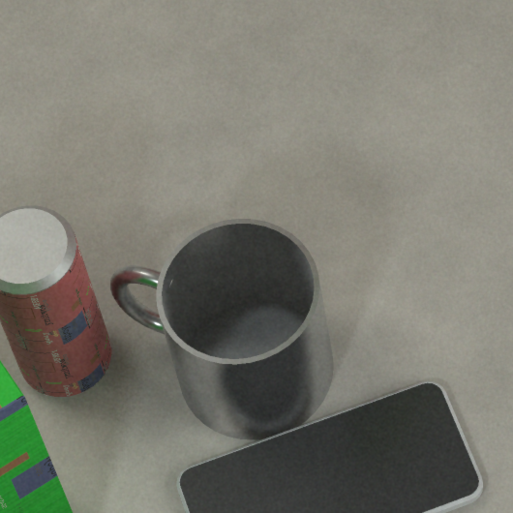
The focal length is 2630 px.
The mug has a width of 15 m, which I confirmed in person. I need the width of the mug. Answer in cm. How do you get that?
15 m can't be right, so I'll go by the picture.
Distance from the camera ≈ 143.3 cm
Edge pixels: (173, 364), (321, 292)
Apparent size = sqrt((321 - 173)^2 + (364 - 292)^2) = 165 px
Physical size = distance from the camera * apparent size / focal length = 143.3 * 165 / 2630 = 9.0 cm
